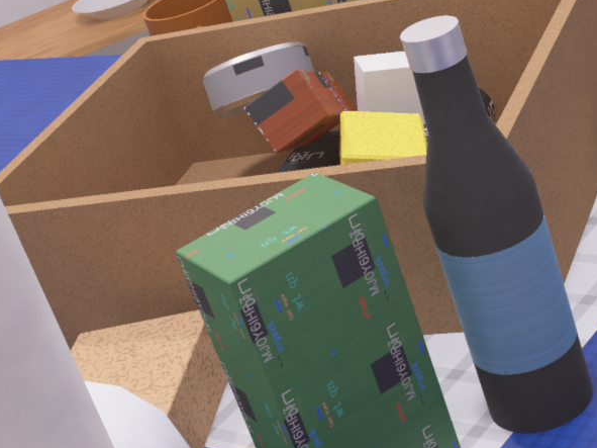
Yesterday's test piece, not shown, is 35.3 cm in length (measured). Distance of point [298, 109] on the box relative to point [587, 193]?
20.6 cm.
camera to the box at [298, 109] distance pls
96.2 cm.
